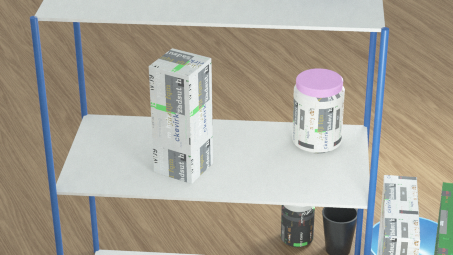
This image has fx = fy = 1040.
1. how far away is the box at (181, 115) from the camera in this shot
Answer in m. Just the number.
1.64
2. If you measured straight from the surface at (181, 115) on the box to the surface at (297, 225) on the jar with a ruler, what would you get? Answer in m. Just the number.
0.49
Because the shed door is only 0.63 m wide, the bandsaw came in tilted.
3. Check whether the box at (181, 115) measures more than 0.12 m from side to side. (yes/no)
No
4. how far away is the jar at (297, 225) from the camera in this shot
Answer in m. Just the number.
2.02
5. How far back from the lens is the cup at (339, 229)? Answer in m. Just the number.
1.99
